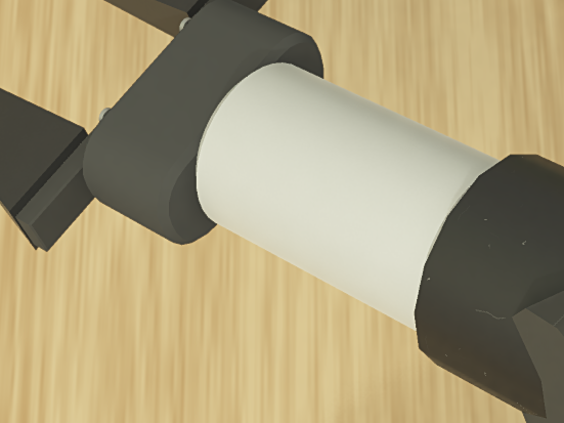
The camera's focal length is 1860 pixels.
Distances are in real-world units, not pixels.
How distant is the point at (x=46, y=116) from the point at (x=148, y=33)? 0.197 m.
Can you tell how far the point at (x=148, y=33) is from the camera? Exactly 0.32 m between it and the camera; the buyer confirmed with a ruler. 0.32 m.
